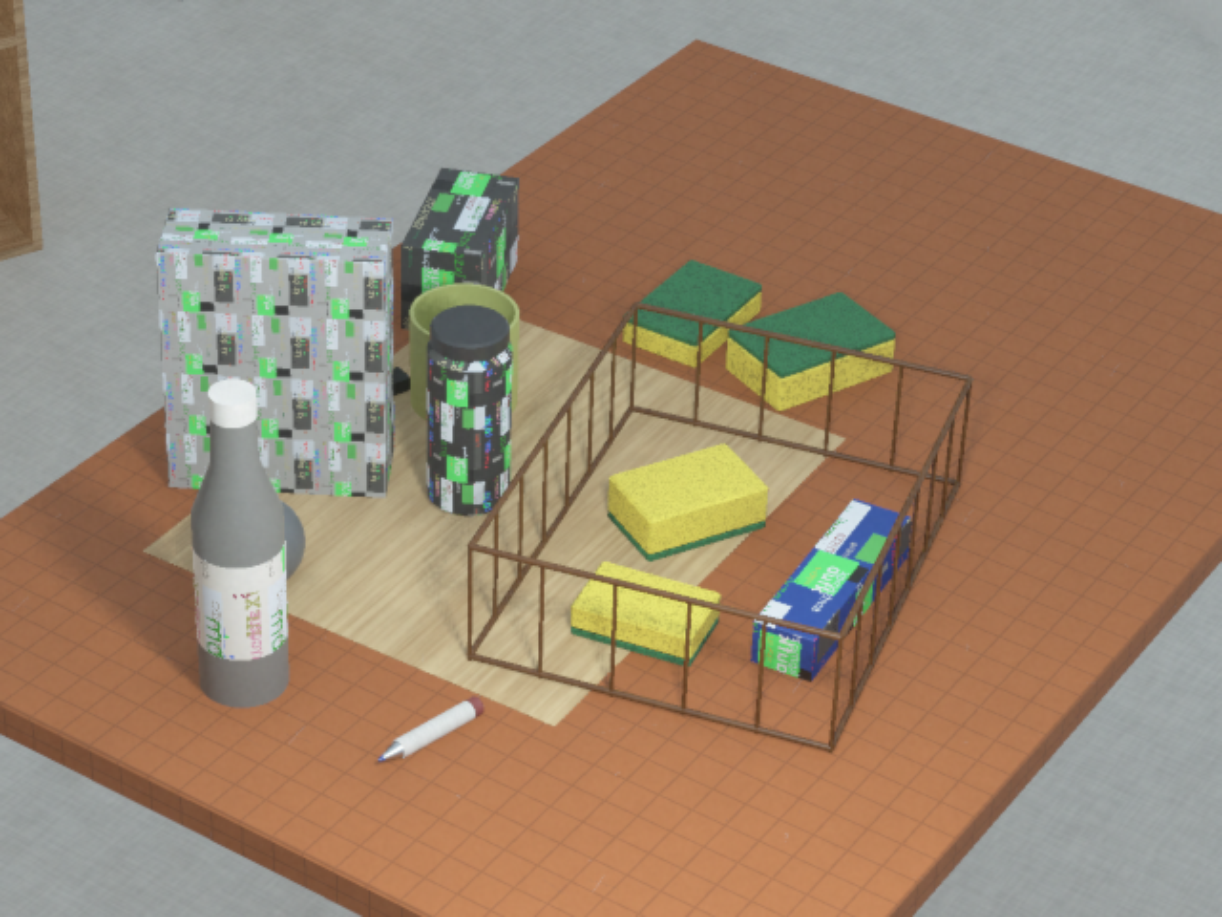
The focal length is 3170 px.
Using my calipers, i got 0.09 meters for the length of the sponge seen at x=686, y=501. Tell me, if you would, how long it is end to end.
0.09 meters
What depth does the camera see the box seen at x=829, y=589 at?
around 1.81 meters
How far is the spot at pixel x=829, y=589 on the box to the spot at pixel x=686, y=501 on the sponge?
around 0.11 meters
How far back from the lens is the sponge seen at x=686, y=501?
around 1.88 meters
